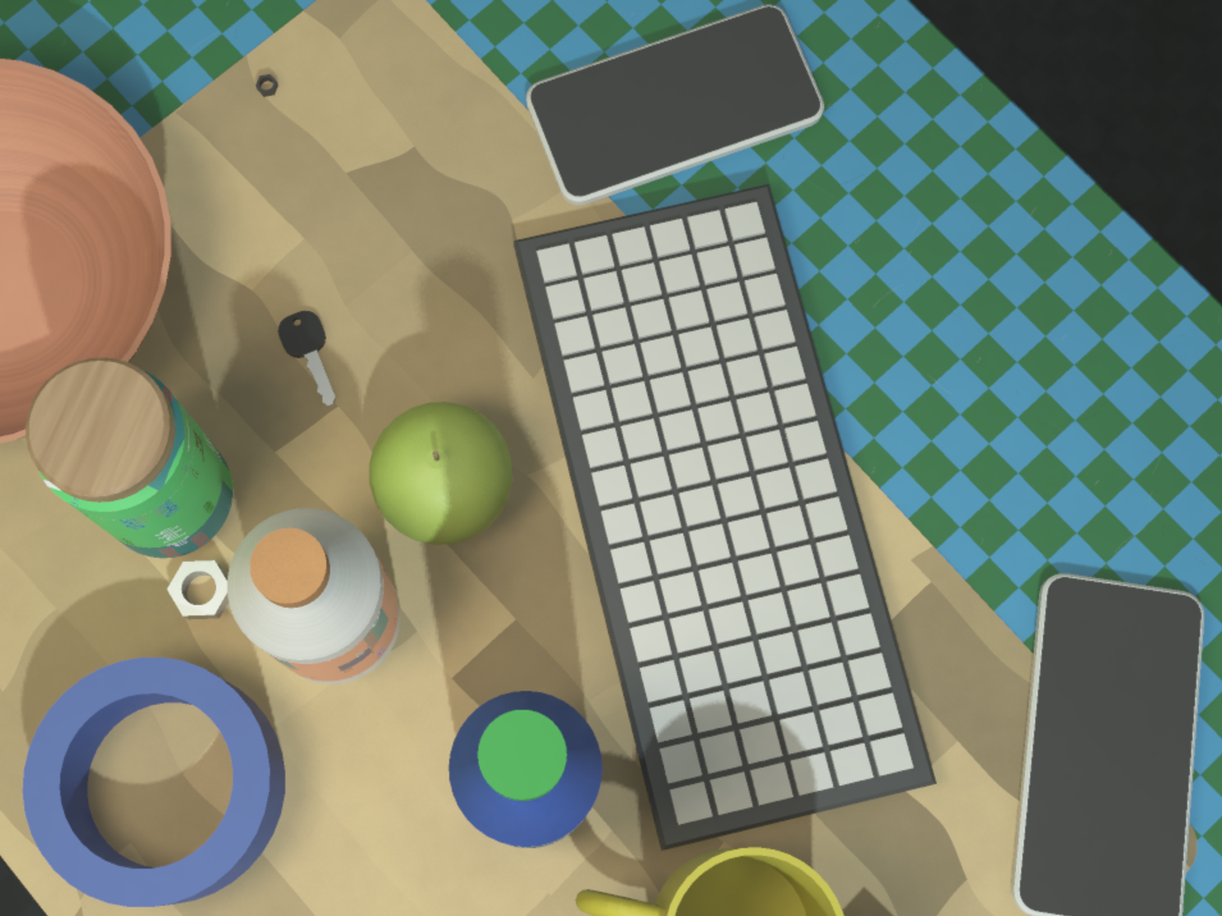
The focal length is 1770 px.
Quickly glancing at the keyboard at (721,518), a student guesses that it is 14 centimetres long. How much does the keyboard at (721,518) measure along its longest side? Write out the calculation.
Distance ~ 83.8 cm
Edges: (650, 210), (798, 816)
Size in the image = sqrt((798 - 650)**2 + (816 - 210)**2) = 624 px
Physical size = distance * size in the image / focal length = 83.8 * 624 / 1770 = 29.5 cm
